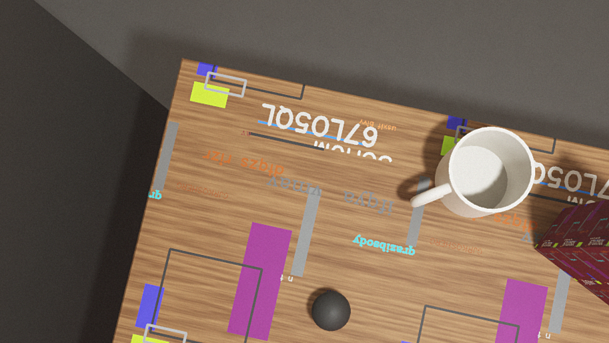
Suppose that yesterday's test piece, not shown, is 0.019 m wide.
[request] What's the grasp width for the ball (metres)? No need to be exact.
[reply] About 0.04 m.
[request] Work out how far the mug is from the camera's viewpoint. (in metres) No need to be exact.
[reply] About 0.66 m.
